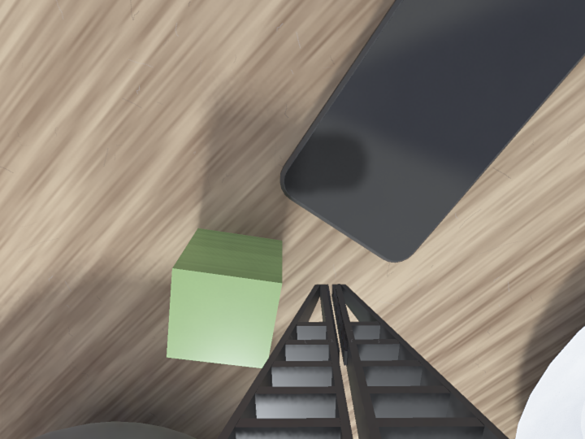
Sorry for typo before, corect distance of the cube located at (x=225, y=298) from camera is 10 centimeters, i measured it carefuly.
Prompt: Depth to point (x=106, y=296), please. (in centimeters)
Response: about 13.4cm

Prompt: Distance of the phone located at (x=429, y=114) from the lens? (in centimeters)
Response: about 10.8cm

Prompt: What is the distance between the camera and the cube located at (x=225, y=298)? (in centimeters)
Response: 10cm

